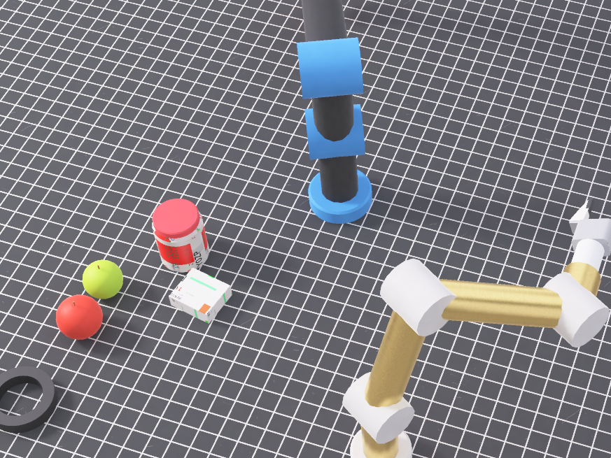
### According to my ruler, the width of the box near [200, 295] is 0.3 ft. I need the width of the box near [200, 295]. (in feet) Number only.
0.3

